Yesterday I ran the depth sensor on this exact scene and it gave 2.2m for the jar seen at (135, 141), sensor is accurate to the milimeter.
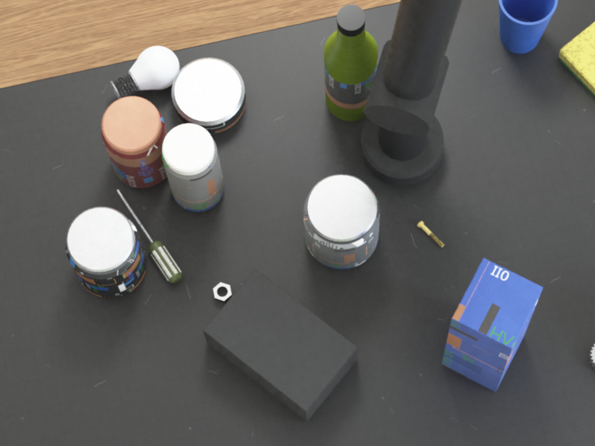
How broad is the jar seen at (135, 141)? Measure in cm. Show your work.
Depth = 220.0 cm (given)
Opposite edges: (107, 150), (166, 133)
Span in pixels = √((166 − 107)² + (150 − 133)²) = 61 px
Focal length ≈ 1790 px
Real span = depth × span in pixels / focal length = 220.0 × 61 / 1790 = 7.5 cm
